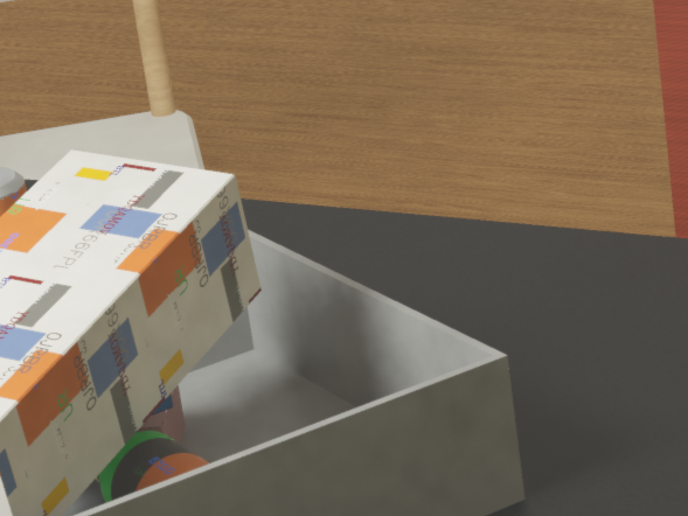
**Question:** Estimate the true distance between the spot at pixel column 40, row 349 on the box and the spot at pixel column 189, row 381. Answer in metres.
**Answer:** 0.275 m

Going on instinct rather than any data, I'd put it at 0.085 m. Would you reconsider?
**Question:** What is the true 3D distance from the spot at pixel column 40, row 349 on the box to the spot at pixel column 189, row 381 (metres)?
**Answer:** 0.275 m

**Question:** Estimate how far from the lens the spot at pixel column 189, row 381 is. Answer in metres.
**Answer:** 1.363 m

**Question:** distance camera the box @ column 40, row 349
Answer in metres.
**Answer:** 1.094 m

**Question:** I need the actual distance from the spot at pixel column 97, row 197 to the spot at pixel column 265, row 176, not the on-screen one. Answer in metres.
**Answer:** 2.812 m

